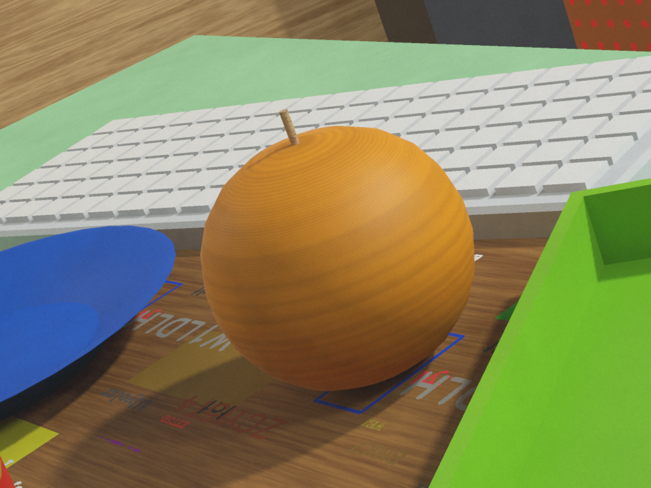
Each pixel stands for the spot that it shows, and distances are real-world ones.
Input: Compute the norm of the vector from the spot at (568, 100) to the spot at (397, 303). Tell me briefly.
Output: 0.192 m or so.
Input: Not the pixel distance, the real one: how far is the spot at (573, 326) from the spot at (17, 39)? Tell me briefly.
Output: About 2.866 m apart.
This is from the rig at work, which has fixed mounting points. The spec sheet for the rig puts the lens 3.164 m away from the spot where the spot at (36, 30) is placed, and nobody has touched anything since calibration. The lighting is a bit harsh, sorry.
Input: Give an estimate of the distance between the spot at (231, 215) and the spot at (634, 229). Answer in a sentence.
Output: It comes to 0.119 m.
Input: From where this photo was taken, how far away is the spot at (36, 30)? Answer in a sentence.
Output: The depth is 3.164 m.
